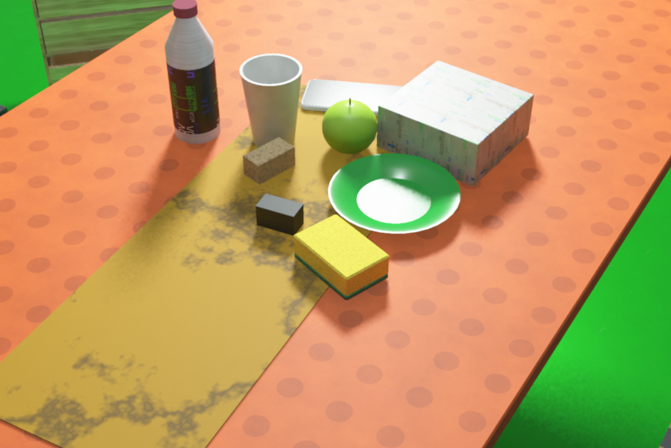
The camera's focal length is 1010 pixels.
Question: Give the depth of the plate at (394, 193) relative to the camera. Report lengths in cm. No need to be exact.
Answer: The depth is 123 cm.

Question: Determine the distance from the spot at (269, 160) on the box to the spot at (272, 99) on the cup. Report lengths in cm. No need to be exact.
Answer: Roughly 8 cm.

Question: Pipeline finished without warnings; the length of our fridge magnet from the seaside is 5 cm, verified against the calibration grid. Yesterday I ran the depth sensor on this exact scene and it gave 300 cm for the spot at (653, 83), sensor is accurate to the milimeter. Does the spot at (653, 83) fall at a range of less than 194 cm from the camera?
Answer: no

